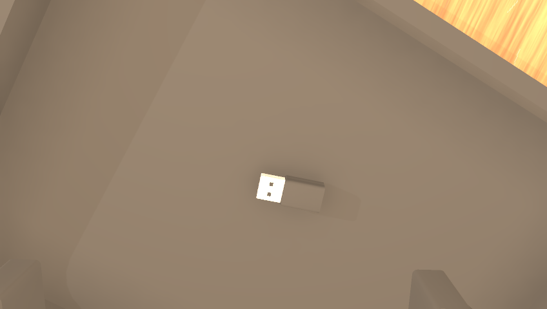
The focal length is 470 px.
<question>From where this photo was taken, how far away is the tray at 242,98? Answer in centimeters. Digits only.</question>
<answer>22.2</answer>
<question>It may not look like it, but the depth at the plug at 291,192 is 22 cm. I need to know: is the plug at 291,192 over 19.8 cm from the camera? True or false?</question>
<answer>true</answer>
